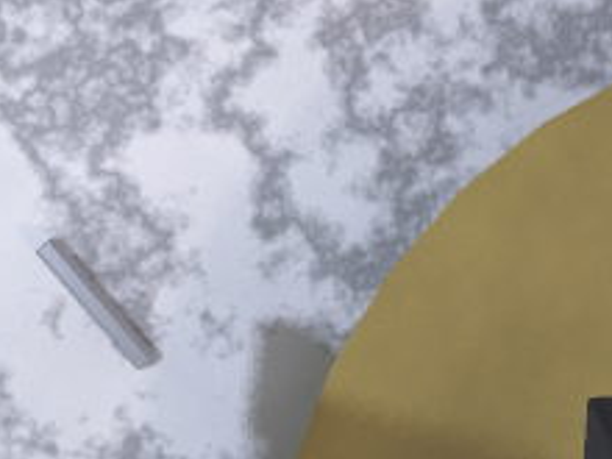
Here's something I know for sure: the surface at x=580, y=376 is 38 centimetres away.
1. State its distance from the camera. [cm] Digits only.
38
